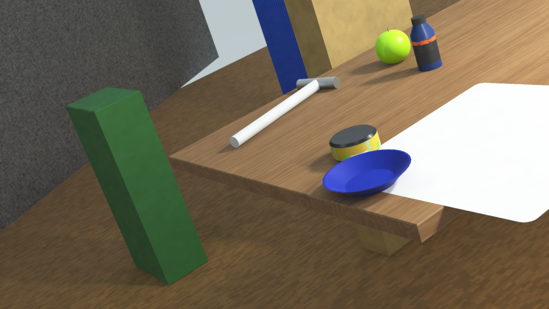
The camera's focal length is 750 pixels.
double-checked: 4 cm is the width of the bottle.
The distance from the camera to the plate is 97 cm.
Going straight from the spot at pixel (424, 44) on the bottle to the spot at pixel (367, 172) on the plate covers 38 cm.
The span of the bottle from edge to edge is 4 cm.
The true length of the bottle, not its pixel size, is 10 cm.
